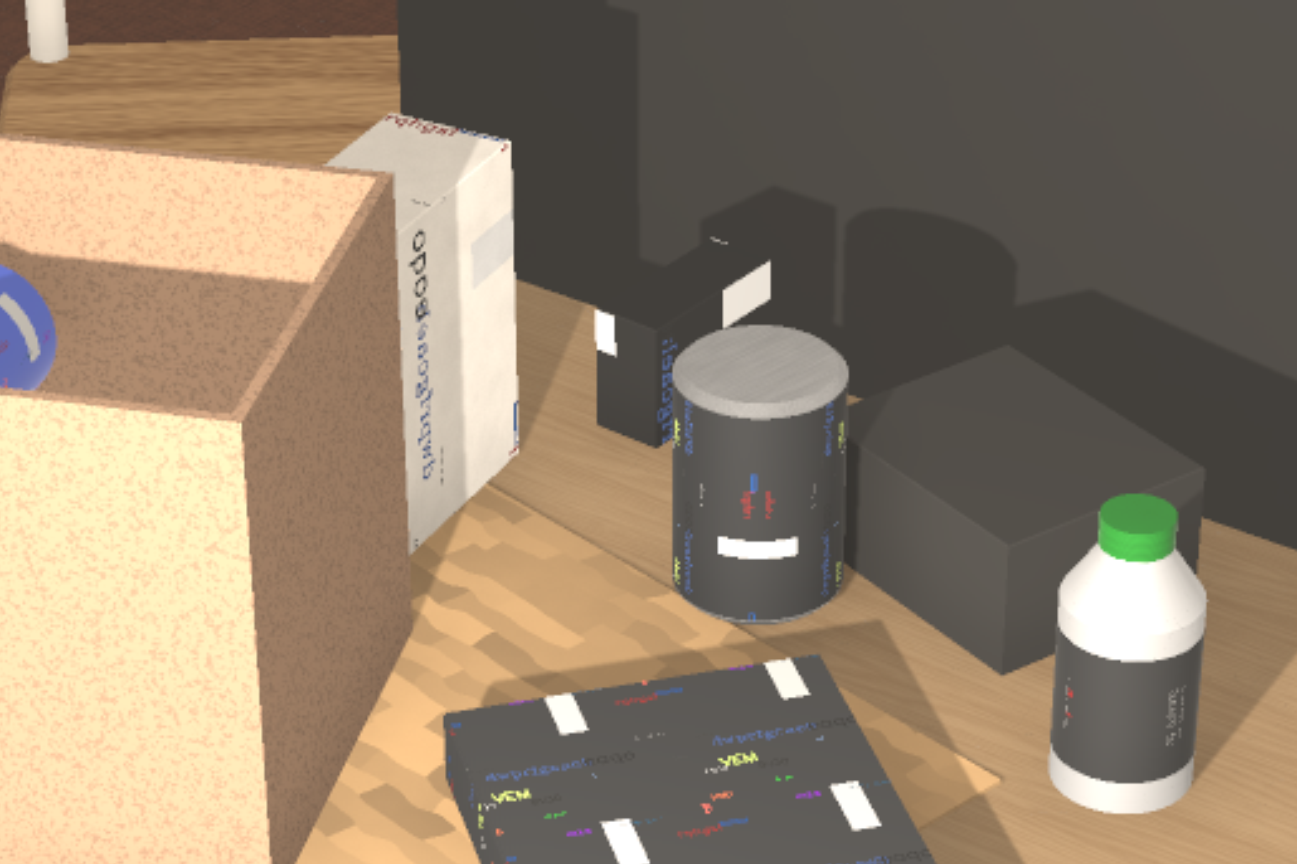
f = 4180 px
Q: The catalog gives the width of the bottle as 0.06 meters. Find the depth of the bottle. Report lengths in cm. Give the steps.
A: True size = 6.0 cm (given)
Edges: (1055, 648), (1198, 658)
Size in the image = sqrt((1198 - 1055)**2 + (658 - 648)**2) = 143 px
Distance from the camera = focal length * true size / size in the image = 4180 * 6.0 / 143 = 175.4 cm
